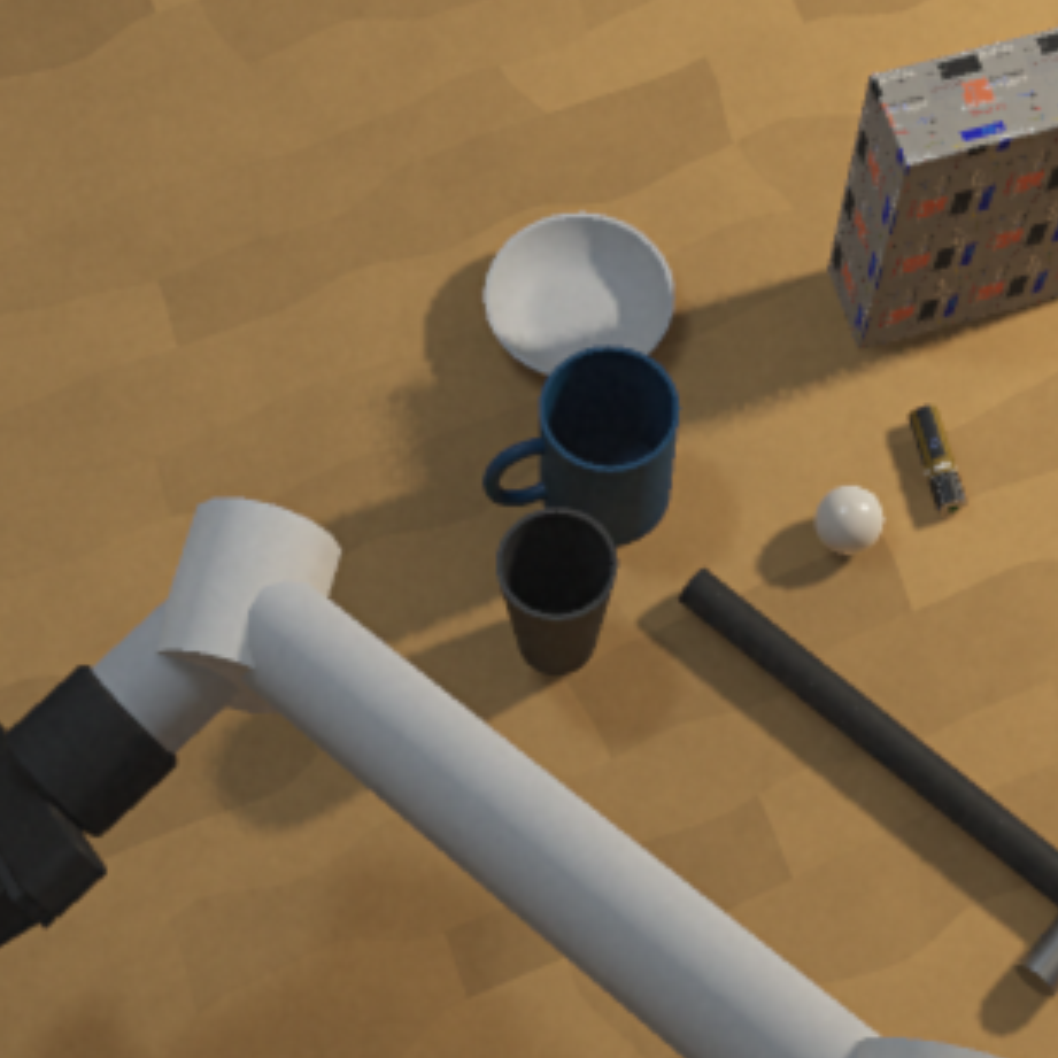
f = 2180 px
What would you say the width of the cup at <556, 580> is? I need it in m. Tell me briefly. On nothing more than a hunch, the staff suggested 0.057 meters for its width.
Looks like 0.061 meters.

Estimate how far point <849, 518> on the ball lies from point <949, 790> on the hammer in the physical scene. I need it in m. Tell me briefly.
roughly 0.169 meters

